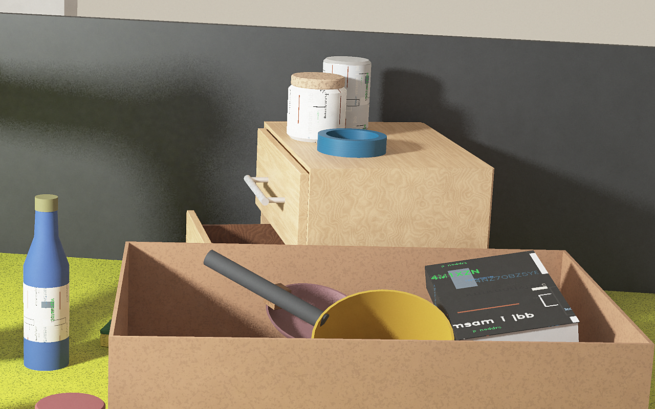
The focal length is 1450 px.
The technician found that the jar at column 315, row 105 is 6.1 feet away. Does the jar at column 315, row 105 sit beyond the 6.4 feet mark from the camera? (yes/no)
No.

